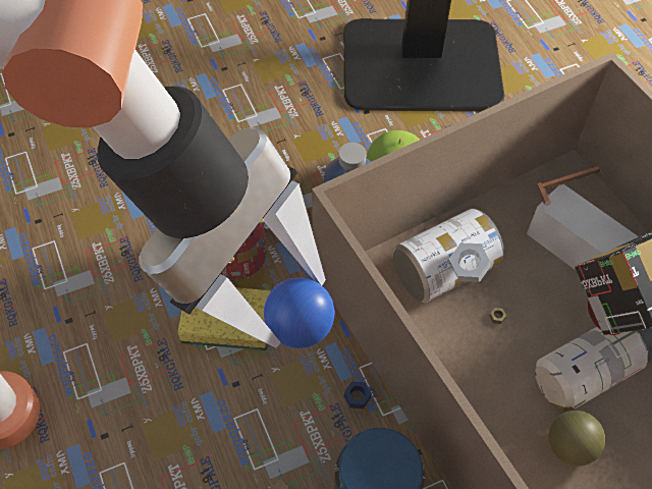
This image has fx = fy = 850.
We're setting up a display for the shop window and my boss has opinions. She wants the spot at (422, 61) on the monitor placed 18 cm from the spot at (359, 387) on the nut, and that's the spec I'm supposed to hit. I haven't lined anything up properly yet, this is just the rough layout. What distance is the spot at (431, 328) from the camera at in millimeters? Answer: Roughly 985 mm.
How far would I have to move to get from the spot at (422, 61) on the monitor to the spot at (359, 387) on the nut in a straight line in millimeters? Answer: Roughly 498 mm in a straight line.
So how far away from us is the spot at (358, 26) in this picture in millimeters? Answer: The depth is 1231 mm.
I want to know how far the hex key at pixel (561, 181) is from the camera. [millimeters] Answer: Approximately 1008 mm.
